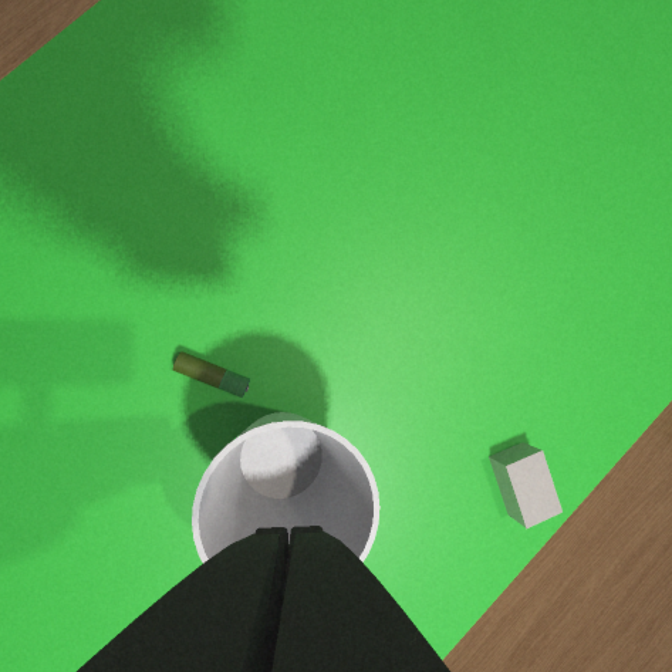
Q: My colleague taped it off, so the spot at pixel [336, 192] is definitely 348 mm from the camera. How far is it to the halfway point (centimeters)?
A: 17.4
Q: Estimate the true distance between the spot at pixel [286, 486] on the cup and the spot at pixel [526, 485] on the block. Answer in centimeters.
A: 21.6
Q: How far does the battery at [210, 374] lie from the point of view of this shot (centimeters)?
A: 31.1
